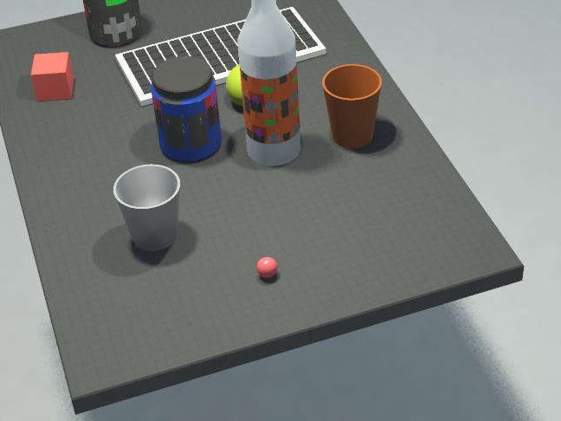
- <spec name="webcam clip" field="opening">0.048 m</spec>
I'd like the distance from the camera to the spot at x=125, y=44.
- about 1.9 m
